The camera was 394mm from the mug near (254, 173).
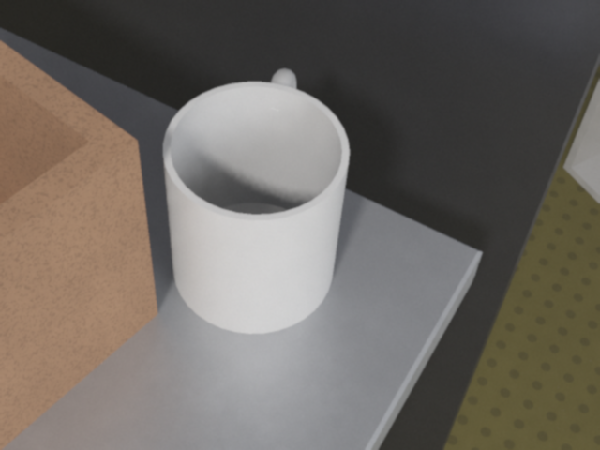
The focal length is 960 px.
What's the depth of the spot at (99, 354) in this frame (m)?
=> 0.357
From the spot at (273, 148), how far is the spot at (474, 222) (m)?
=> 0.166
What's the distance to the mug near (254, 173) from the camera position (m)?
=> 0.394
